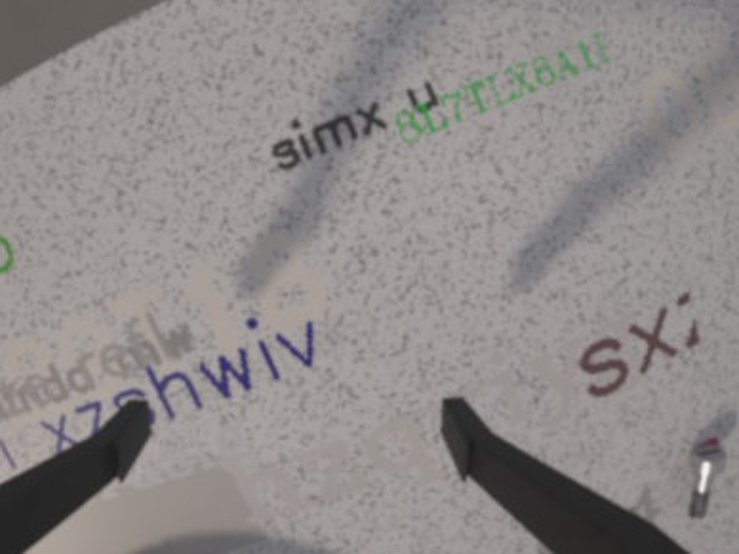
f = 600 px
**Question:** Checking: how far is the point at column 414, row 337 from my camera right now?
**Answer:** 18.6 centimetres

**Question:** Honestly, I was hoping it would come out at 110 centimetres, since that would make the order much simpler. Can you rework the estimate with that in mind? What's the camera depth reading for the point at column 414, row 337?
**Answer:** 18.6 centimetres

